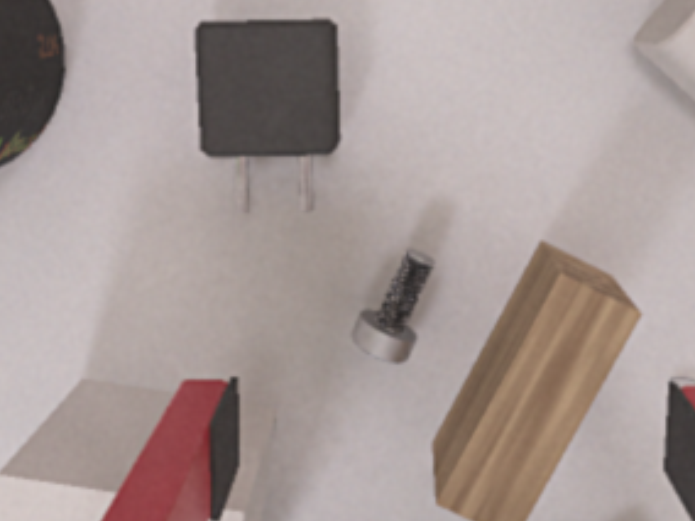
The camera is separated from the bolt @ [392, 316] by 28.2 centimeters.
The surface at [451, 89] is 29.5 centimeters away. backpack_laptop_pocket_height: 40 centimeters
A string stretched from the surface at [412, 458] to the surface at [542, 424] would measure 6.3 centimeters.
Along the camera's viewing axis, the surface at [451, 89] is 29.5 centimeters out.
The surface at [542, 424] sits 27.9 centimeters from the camera.
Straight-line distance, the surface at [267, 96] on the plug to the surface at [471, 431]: 11.6 centimeters.
